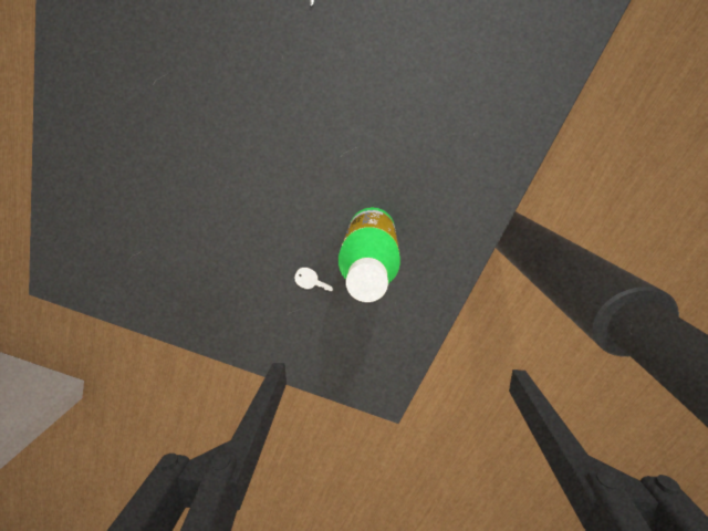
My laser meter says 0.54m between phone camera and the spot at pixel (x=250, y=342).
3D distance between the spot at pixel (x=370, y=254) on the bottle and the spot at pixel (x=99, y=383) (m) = 1.93
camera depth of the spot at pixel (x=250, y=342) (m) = 0.54
